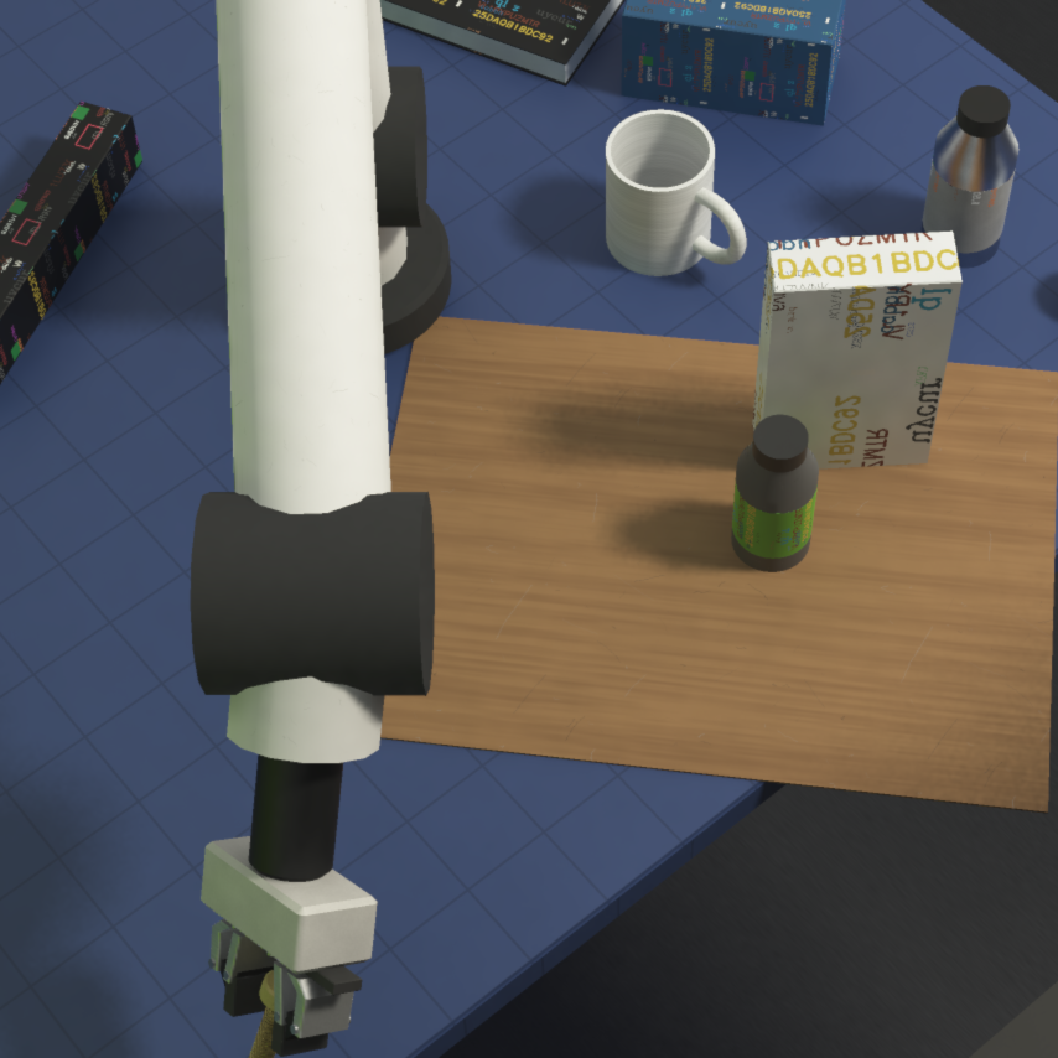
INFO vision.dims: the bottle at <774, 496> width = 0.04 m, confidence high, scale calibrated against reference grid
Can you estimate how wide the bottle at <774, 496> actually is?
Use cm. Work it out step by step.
Physical span = 4.0 cm (given)
No estimate is needed, so the answer is 4.0 cm.
